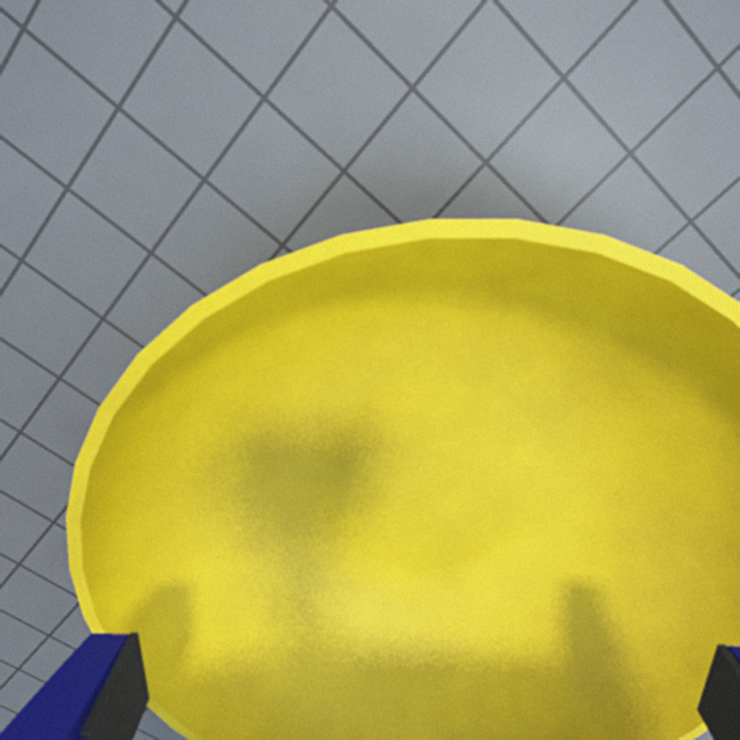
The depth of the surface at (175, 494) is 15.2cm.
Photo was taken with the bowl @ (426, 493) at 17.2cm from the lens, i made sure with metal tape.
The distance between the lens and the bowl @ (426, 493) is 17.2cm.
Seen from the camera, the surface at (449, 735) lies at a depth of 17.8cm.
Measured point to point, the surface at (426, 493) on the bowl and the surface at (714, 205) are 10.6cm apart.
